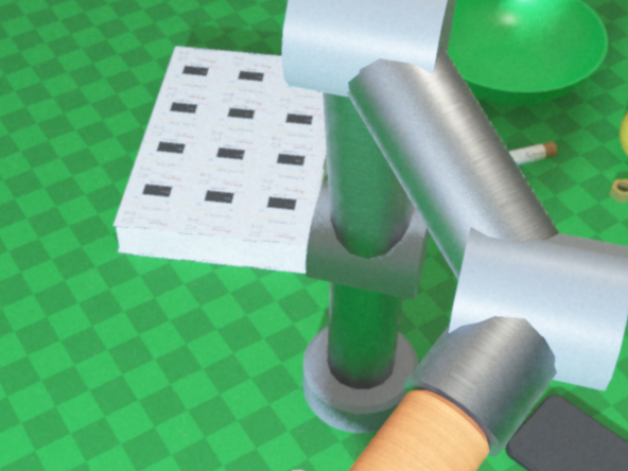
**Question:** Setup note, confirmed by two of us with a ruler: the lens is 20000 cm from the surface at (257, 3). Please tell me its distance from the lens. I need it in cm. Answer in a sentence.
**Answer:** About 119 cm, going by the photo. Is 20000 cm a typo?

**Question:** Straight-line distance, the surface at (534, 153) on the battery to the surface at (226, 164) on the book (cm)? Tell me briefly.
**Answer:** Straight line: 29.1 cm.

